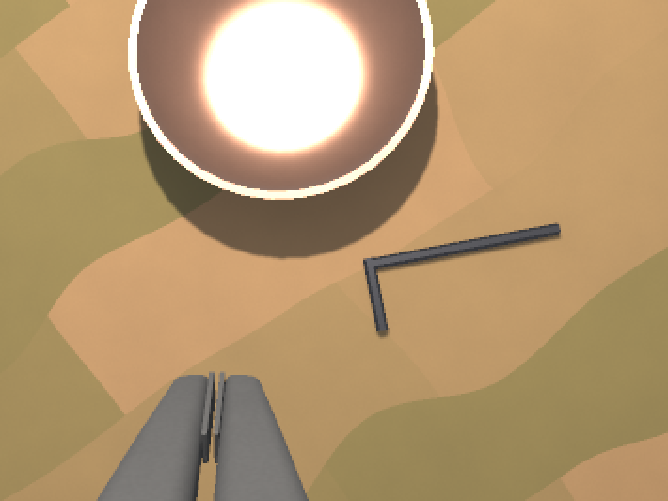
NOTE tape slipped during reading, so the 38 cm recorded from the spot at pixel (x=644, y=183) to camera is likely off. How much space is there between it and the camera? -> approximately 41.4 cm
